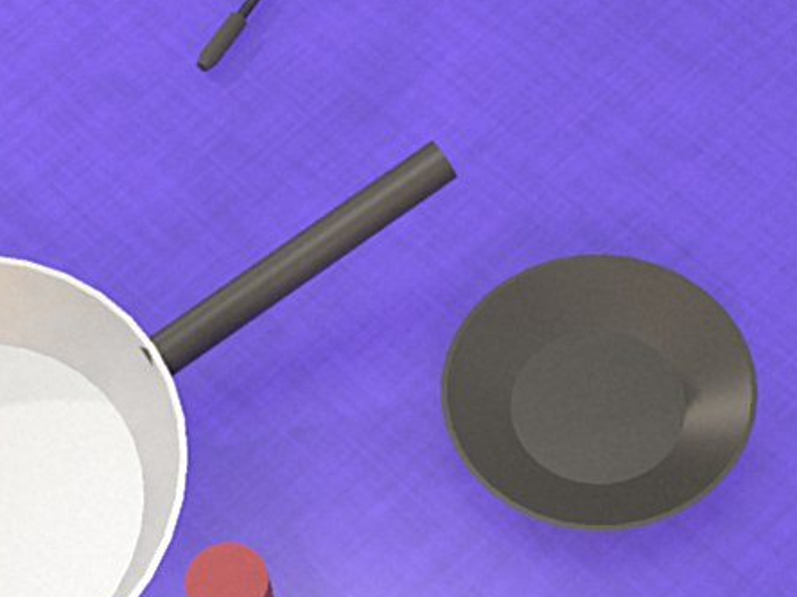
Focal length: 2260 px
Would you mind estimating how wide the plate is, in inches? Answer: ~5.8in
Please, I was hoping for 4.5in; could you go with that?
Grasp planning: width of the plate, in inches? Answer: ~5.8in
